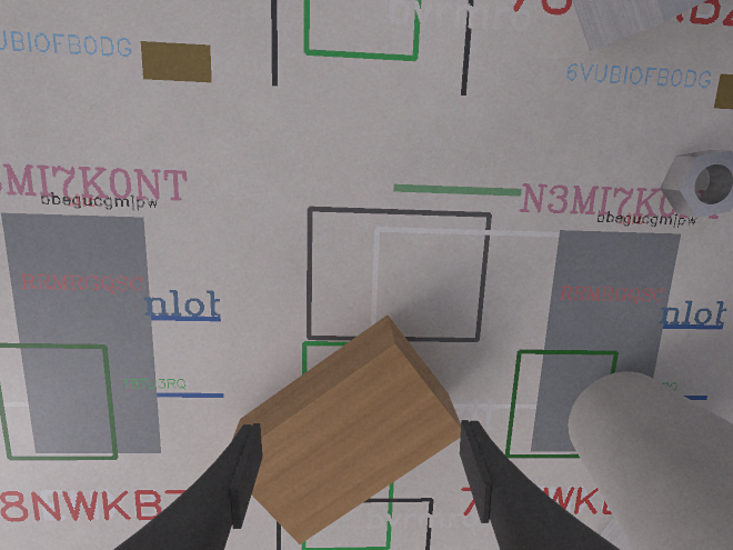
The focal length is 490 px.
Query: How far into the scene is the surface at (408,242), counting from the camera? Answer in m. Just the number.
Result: 0.217
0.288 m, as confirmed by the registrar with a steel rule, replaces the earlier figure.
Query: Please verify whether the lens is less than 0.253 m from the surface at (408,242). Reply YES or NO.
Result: NO
